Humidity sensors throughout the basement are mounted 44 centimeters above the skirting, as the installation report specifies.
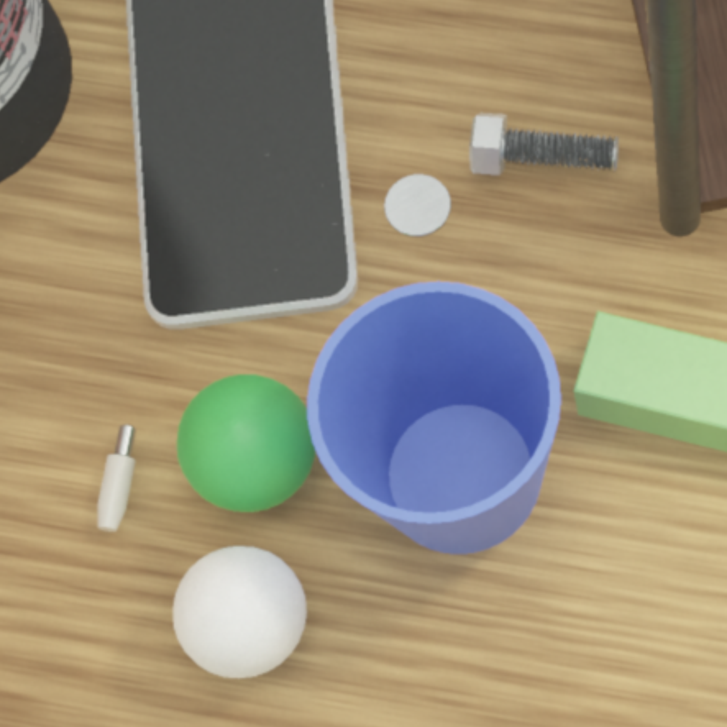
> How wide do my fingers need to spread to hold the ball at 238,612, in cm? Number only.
3.9
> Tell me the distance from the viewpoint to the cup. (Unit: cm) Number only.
78.5
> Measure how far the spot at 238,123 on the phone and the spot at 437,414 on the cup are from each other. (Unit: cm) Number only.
12.1
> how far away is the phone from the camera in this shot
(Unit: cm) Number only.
81.4
